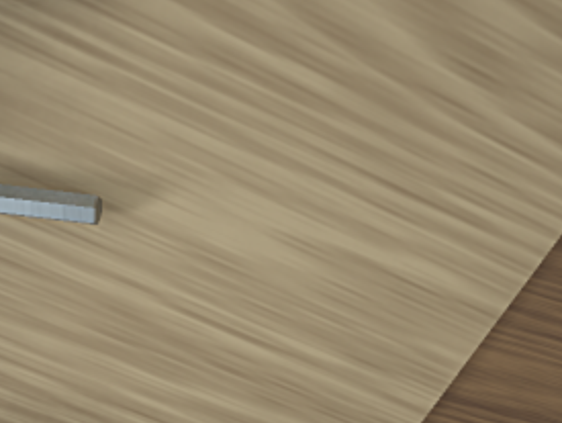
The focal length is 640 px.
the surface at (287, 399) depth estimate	157 mm
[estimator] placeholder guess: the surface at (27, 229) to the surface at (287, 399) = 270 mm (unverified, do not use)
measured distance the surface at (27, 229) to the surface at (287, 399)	74 mm
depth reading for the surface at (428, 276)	144 mm
